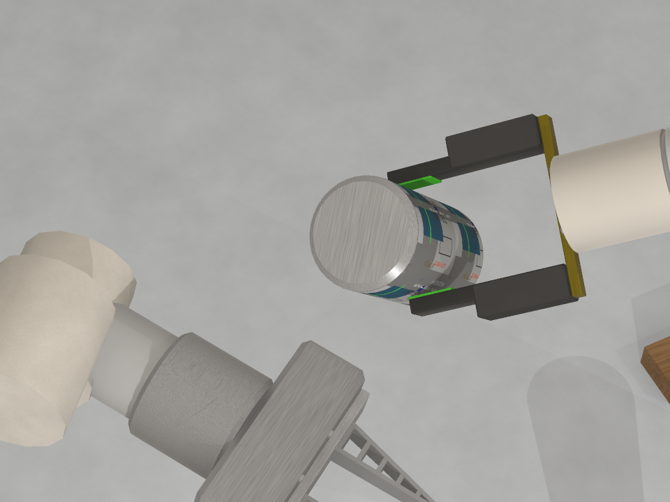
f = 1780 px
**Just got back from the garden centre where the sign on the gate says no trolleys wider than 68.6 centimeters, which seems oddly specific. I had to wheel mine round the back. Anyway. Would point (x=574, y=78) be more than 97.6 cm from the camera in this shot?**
yes

